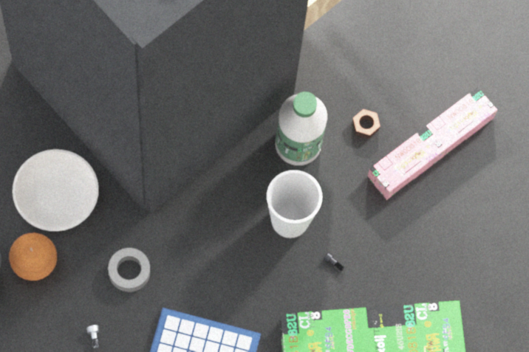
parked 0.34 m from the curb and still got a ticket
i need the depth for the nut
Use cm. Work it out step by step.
Physical size ~ 3.7 cm
Endpoints: (352, 120), (379, 128)
Apparent size = sqrt((379 - 352)**2 + (128 - 120)**2) = 28 px
Focal length ~ 2000 px
Depth = focal length * physical size / apparent size = 2000 * 3.7 / 28 = 264.3 cm
